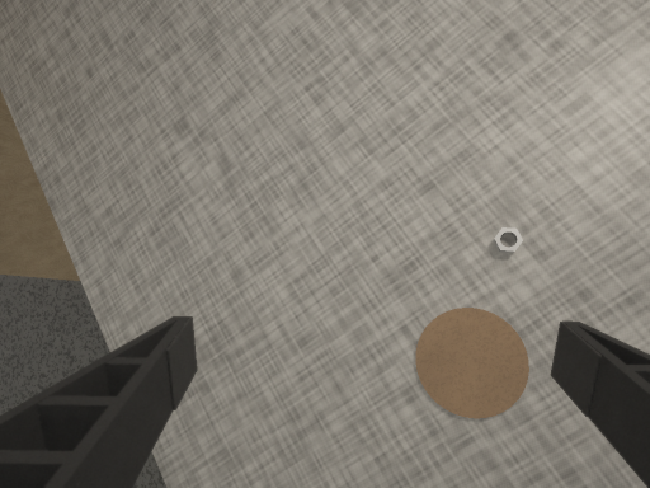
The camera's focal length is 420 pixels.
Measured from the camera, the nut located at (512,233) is 0.352 m away.
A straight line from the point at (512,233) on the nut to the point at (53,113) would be 0.591 m long.
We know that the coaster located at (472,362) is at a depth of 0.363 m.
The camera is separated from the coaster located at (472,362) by 0.363 m.
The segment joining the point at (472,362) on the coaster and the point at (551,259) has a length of 0.111 m.
